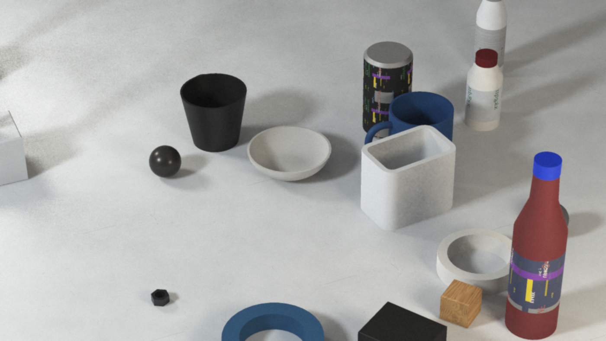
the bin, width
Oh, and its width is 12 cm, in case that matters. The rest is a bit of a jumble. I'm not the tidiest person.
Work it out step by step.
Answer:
Real size = 12.0 cm (as stated)
Answer: 12.0 cm
